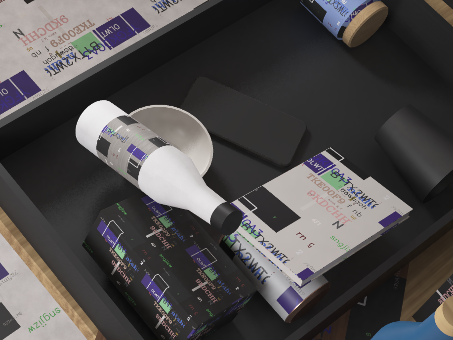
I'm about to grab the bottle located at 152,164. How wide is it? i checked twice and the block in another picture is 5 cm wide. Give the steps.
Distance: about 104.5 cm
Edge pixels: (143, 192), (176, 148)
Apparent size = sqrt((176 - 143)^2 + (192 - 148)^2) = 55 px
Focal length: about 970 px
Physical size = distance * apparent size / focal length = 104.5 * 55 / 970 = 5.9 cm
